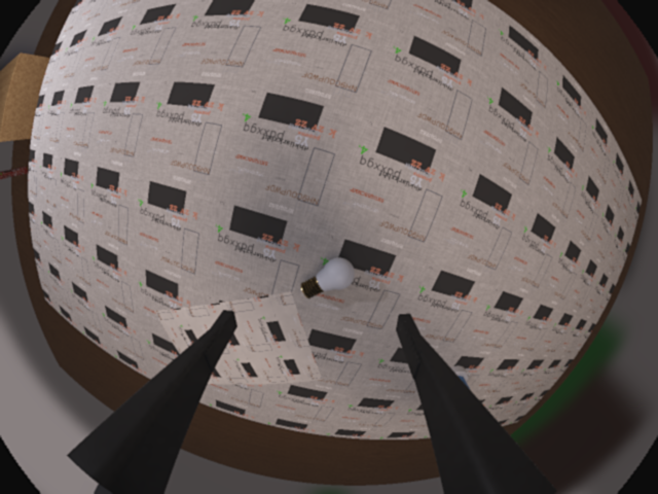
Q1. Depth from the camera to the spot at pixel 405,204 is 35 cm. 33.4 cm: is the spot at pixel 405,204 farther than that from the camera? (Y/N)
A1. Y.

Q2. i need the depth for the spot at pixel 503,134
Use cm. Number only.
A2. 30.6

